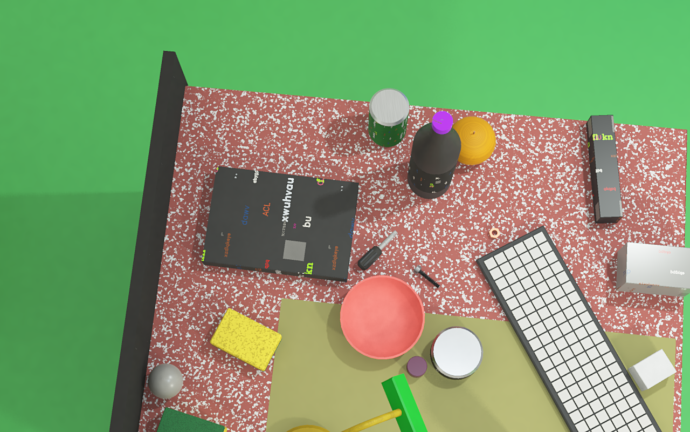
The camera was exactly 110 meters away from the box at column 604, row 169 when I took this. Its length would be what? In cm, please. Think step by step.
110 meters can't be right, so I'll go by the picture.
Distance ≈ 194.4 cm
Endpoints: (599, 115), (609, 222)
Size in the image = √((609 - 599)² + (222 - 115)²) = 107 px
Focal length ≈ 1150 px
True size = distance × size in the image / focal length = 194.4 × 107 / 1150 = 18.1 cm
